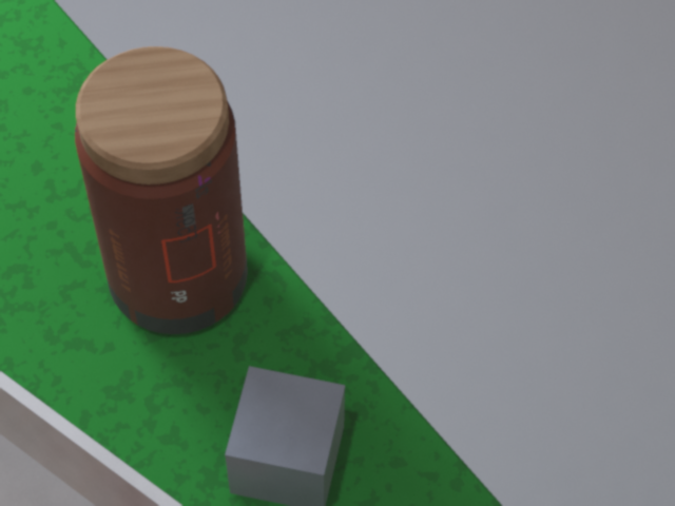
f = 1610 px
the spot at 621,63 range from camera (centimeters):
173.7
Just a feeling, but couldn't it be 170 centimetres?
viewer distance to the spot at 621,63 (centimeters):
173.7
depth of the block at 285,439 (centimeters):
71.4
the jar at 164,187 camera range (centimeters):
67.7
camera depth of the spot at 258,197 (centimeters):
164.6
